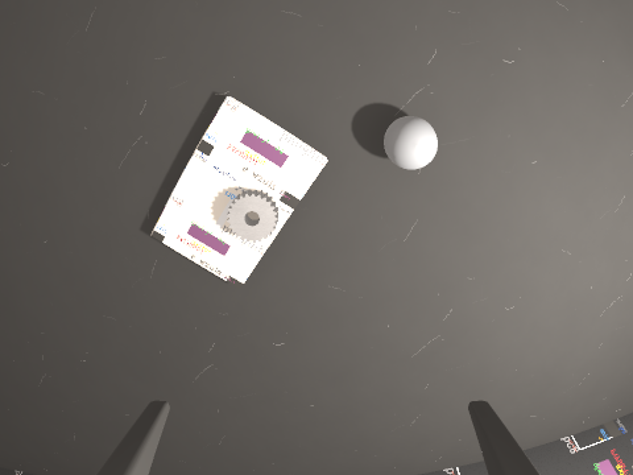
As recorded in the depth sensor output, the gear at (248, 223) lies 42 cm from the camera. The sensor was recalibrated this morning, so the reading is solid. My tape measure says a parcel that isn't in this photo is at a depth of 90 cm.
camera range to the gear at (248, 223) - 42 cm
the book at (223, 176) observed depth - 42 cm
